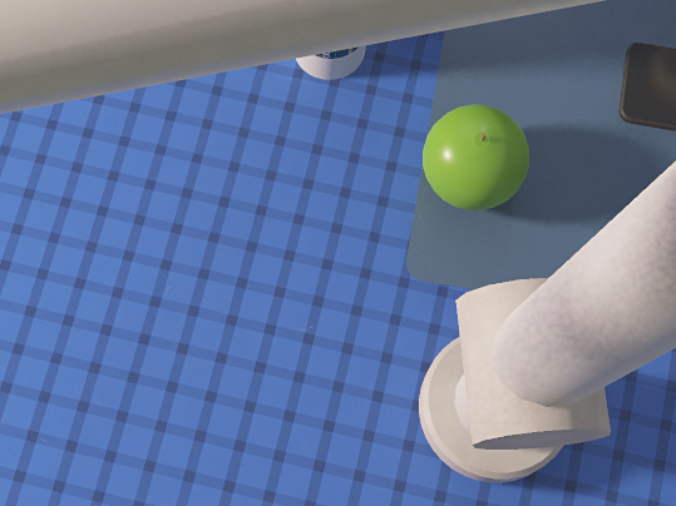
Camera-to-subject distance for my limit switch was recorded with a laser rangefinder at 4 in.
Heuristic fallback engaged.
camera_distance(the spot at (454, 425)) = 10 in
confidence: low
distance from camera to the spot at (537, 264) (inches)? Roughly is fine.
approx. 37 in
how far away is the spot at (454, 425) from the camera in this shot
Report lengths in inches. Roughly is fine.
approx. 35 in
